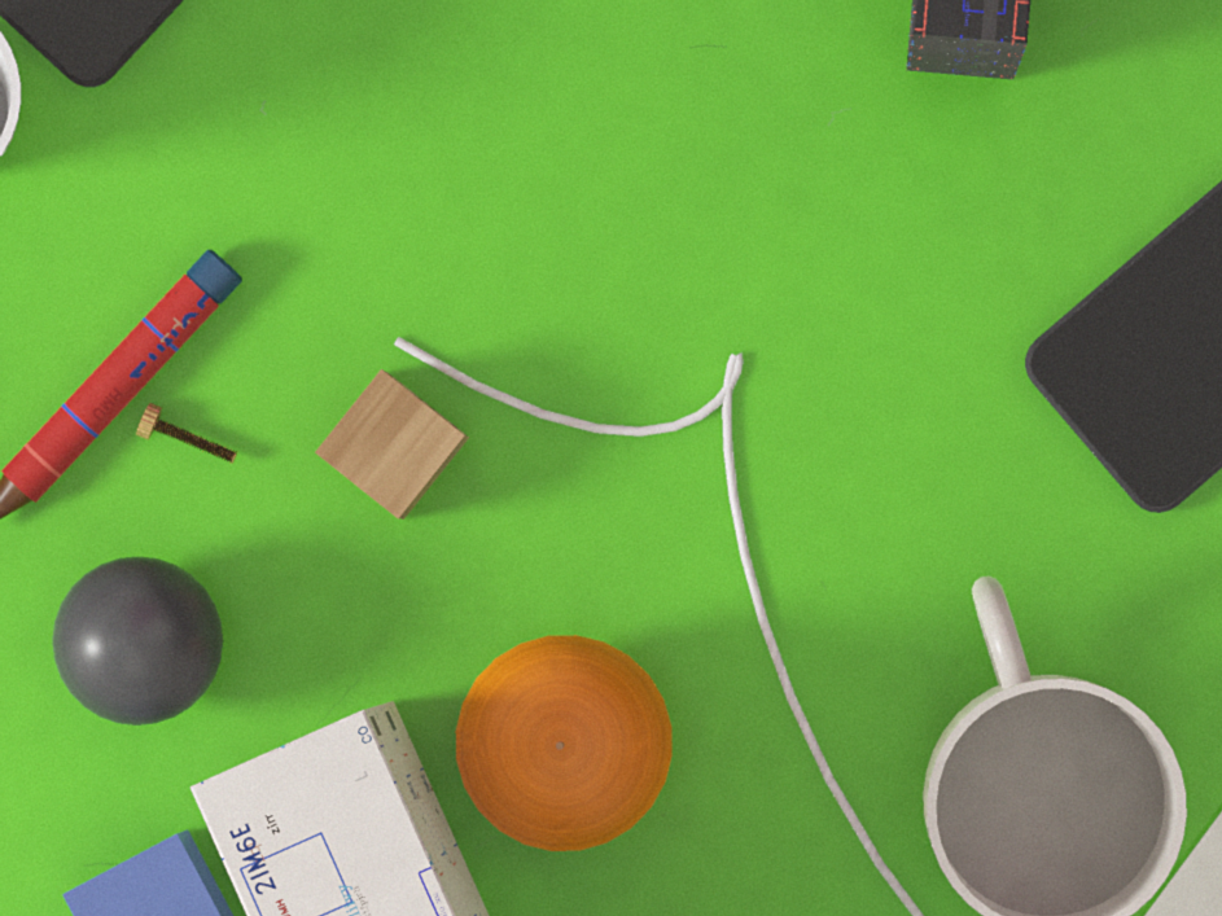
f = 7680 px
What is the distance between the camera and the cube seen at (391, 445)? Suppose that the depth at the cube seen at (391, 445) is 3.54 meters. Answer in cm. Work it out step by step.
Distance from the camera ≈ 354.0 cm, as given
No estimate is needed, so the answer is 354.0 cm.
